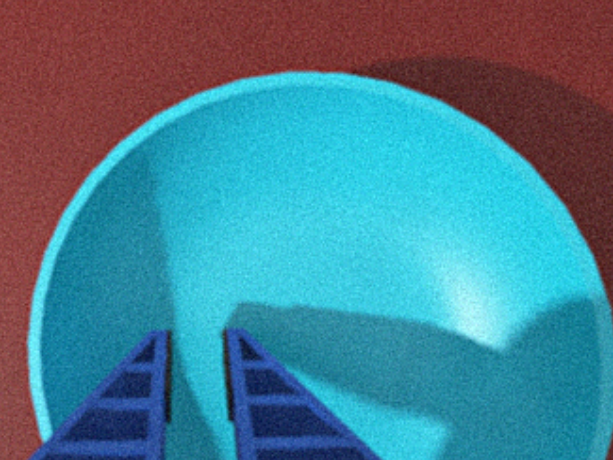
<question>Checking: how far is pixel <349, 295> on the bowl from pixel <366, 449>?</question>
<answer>About 5.5 centimeters</answer>
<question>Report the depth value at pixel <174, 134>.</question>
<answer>About 14 centimeters</answer>
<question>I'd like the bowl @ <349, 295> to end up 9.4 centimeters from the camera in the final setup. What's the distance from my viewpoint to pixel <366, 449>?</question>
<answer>About 11.1 centimeters</answer>
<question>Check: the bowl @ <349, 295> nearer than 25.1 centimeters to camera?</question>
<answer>Yep</answer>
